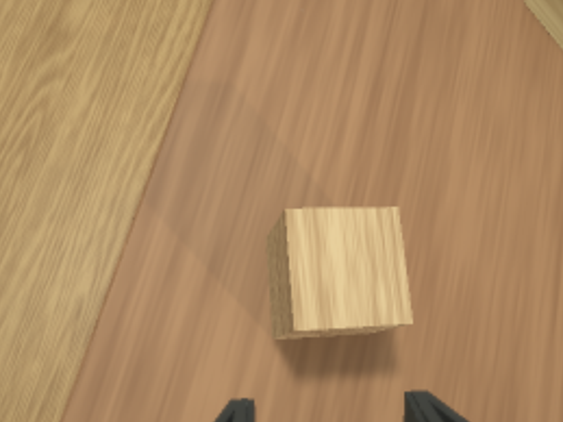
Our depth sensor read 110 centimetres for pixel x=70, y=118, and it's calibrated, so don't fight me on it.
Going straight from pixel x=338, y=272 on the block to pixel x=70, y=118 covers 99.6 centimetres.
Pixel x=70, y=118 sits 110 centimetres from the camera.
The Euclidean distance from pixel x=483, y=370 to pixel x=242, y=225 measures 14.8 centimetres.
